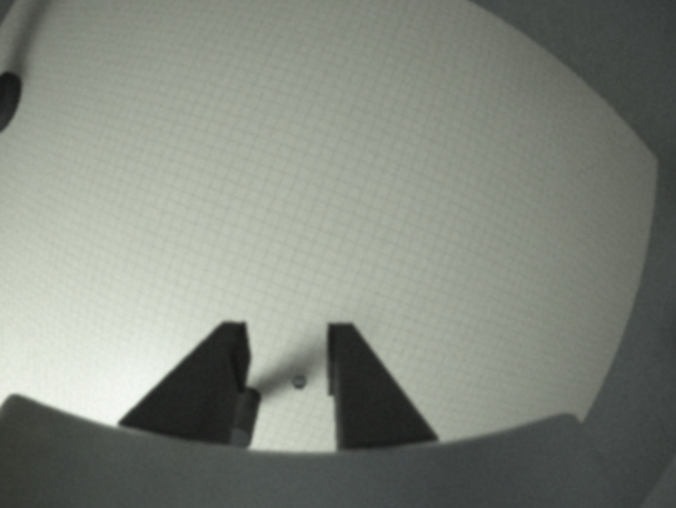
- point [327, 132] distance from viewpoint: 274 millimetres
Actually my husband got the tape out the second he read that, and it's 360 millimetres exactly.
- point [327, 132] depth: 360 millimetres
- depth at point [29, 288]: 327 millimetres
